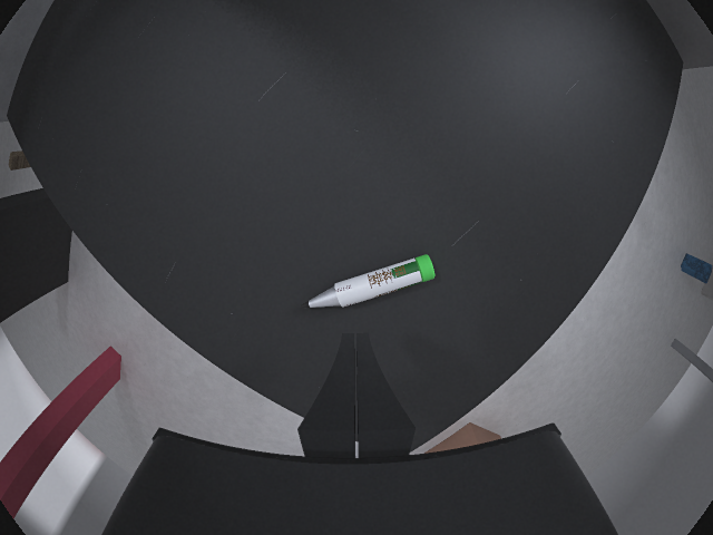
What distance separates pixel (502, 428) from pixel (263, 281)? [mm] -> Around 1578 mm, point to point.
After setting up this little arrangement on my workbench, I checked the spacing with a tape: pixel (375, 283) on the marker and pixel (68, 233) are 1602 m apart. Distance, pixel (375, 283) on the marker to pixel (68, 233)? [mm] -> About 1602 mm, going by the photo. Is 1602 m a typo?
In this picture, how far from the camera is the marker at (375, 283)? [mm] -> That's 161 mm.
